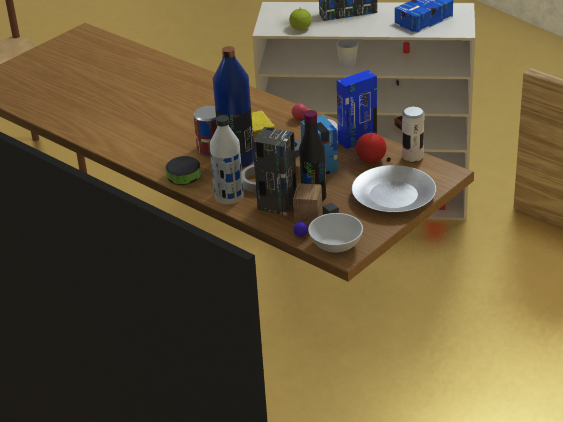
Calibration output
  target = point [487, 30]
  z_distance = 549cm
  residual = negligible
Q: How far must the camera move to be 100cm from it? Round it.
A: 449cm
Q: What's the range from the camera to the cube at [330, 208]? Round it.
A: 283cm
